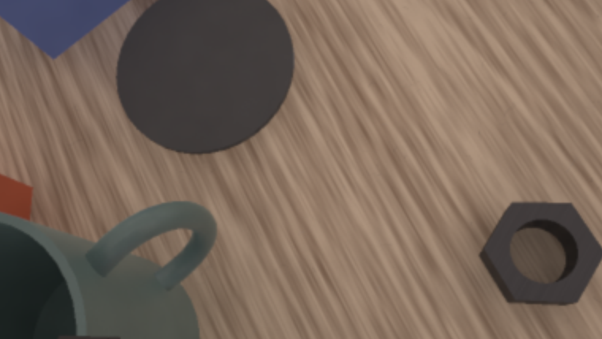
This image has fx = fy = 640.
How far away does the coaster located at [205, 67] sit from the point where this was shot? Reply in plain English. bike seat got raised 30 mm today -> In camera coordinates, the coaster located at [205, 67] has a depth of 313 mm.
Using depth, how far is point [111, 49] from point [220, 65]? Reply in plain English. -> Measured point to point, point [111, 49] and point [220, 65] are 62 mm apart.
